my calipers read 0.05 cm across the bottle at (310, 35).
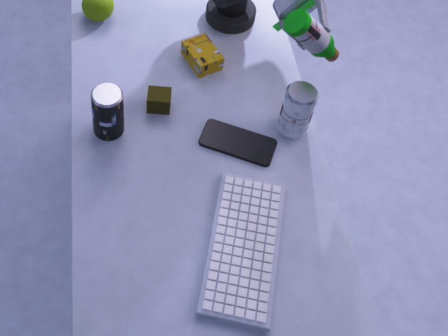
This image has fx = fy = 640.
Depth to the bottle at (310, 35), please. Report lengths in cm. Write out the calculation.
0.05 cm can't be right, so I'll go by the picture.
True size ≈ 5.1 cm
Opposite edges: (303, 46), (321, 26)
Apparent size = √((321 - 303)² + (46 - 26)²) = 27 px
Distance from the camera = focal length · true size / apparent size = 640 · 5.1 / 27 = 120.9 cm
